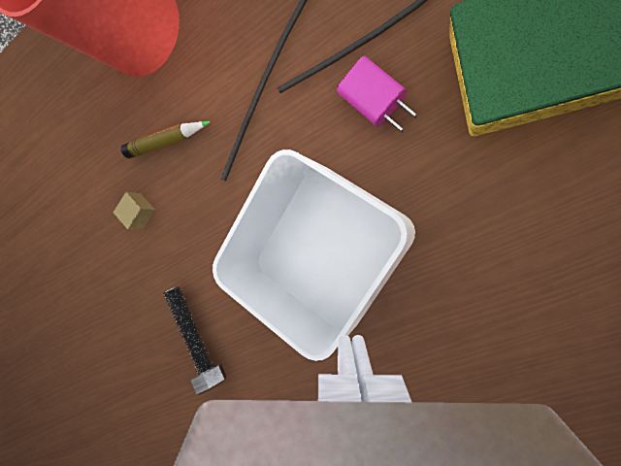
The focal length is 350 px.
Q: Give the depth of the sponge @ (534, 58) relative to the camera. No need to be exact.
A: ~19 centimeters.
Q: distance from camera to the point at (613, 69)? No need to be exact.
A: ~18 centimeters.
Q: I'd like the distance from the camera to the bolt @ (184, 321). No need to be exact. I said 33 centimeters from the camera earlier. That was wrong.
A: ~30 centimeters.
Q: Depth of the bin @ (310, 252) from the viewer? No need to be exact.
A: ~28 centimeters.
